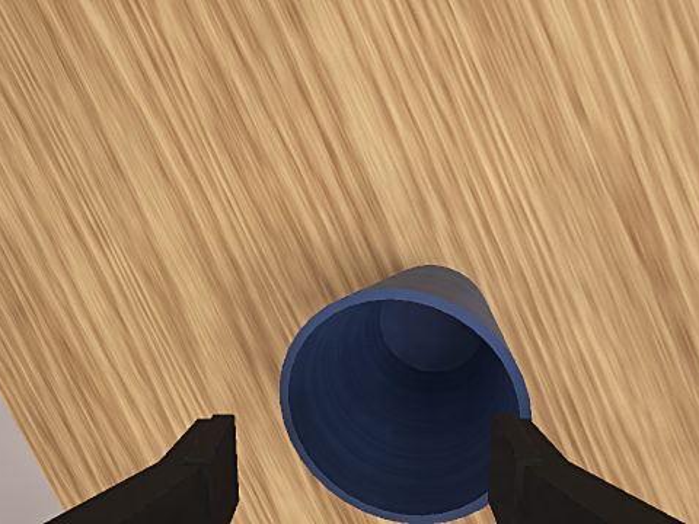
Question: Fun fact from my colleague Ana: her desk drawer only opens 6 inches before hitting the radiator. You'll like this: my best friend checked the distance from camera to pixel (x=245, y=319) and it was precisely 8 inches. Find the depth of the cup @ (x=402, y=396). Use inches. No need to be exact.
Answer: 6

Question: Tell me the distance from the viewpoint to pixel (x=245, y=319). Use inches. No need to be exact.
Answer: 8

